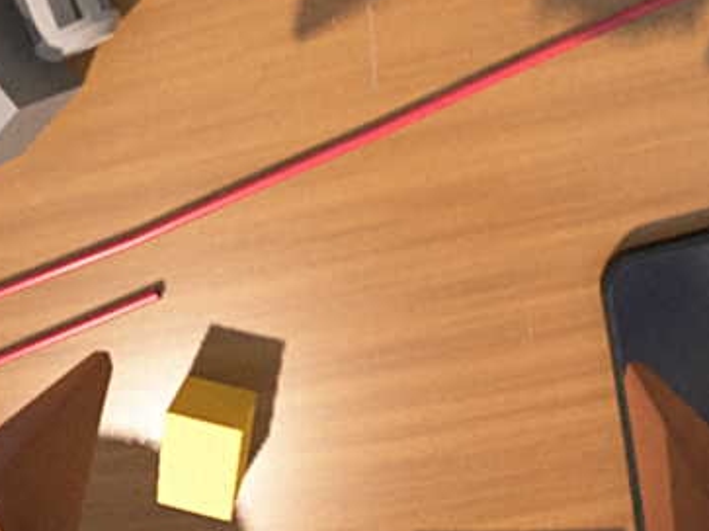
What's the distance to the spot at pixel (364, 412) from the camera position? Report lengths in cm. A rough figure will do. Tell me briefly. Approximately 21 cm.
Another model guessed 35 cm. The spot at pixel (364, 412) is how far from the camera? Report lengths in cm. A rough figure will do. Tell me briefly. Its depth is about 21 cm.
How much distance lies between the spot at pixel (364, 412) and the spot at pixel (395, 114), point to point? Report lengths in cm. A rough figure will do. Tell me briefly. ~8 cm
